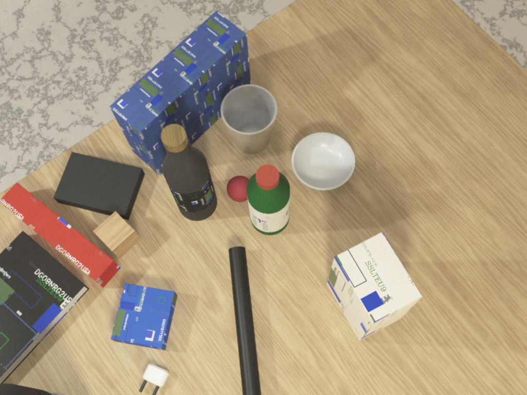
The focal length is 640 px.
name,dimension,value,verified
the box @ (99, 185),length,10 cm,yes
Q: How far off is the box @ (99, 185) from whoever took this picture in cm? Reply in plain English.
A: The depth is 81.6 cm.
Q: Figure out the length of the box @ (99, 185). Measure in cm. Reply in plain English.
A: Using the given value, 10 cm.
